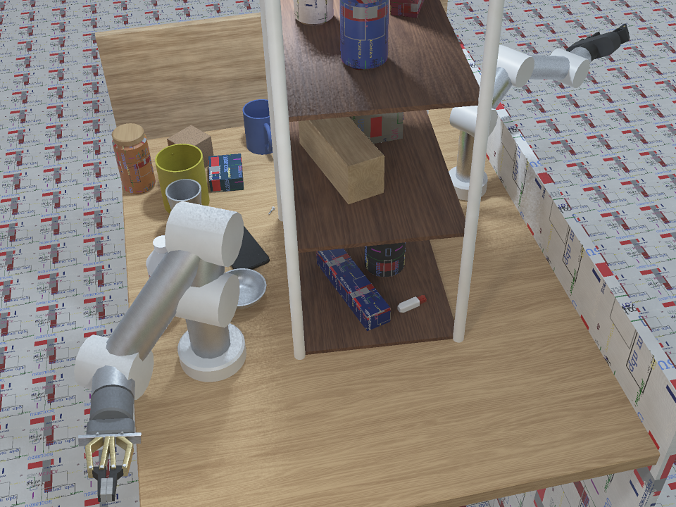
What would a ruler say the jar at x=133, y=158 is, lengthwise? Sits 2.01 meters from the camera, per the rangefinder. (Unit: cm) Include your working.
Depth = 201.0 cm (given)
Opposite edges: (125, 124), (142, 193)
Size in the image = sqrt((142 - 125)^2 + (193 - 124)^2) = 71 px
Focal length ≈ 860 px
Real size = depth * size in the image / focal length = 201.0 * 71 / 860 = 16.6 cm
